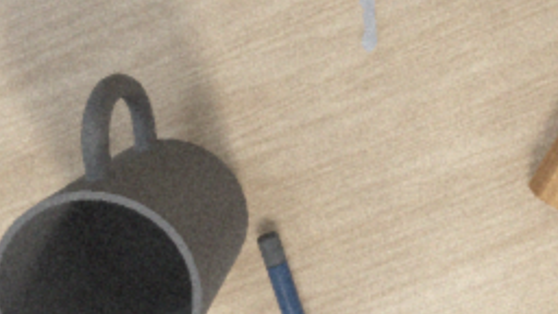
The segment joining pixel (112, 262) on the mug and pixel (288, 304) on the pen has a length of 3.5 inches.
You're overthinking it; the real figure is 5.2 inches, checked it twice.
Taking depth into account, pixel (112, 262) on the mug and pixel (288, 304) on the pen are 5.2 inches apart.
